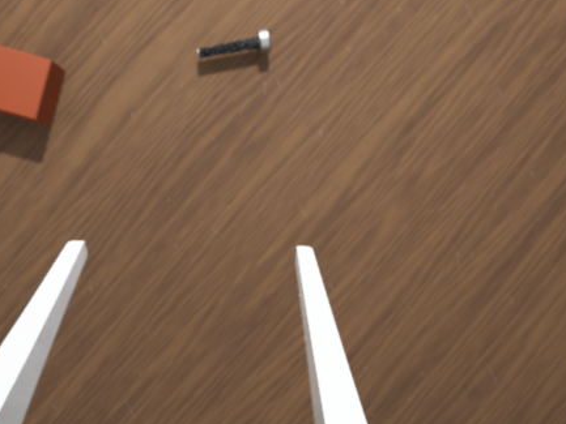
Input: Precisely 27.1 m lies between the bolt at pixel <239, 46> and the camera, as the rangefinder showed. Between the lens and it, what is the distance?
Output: 27.1 m can't be right. It looks like about 27.1 centimeters.
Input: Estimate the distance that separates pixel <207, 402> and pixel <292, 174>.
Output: 16.6 centimeters.
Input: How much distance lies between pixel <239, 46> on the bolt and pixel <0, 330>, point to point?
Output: 24.5 centimeters.
